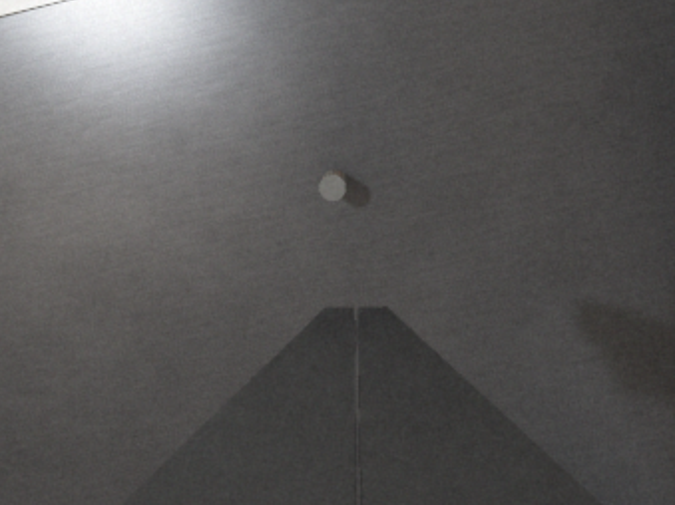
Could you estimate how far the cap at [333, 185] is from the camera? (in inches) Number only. 12.9
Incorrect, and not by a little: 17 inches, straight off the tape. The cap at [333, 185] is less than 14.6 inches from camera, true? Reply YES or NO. NO
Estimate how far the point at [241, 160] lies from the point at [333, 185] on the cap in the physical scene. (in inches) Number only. 3.6
